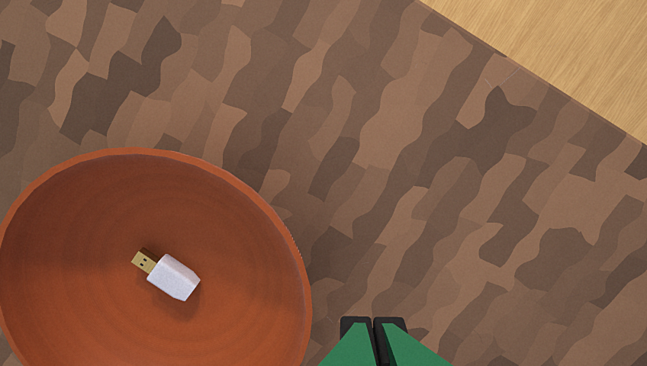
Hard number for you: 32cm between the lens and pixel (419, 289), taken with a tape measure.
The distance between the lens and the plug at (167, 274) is 30.1cm.
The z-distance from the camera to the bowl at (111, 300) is 32.4cm.
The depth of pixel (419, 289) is 32cm.
